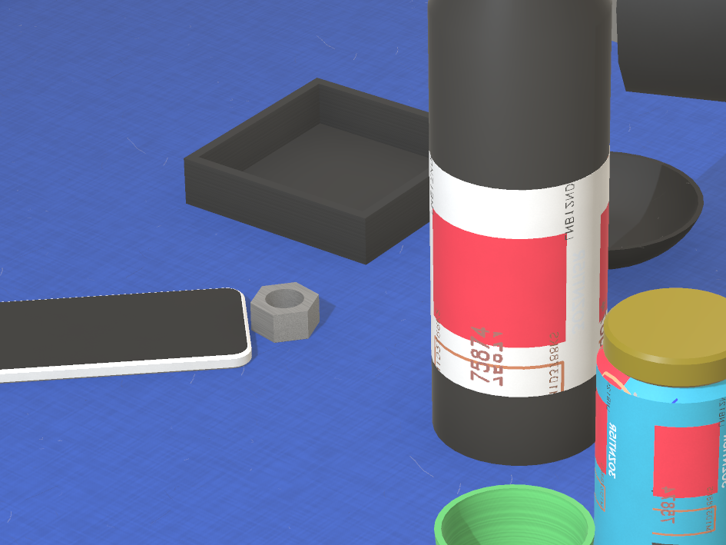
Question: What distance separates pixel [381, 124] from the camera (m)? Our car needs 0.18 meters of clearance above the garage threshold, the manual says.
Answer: 2.06 meters

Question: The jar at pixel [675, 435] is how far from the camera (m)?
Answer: 1.57 meters

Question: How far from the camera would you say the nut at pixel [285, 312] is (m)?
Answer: 1.87 meters

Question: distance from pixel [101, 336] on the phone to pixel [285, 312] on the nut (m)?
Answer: 0.1 meters

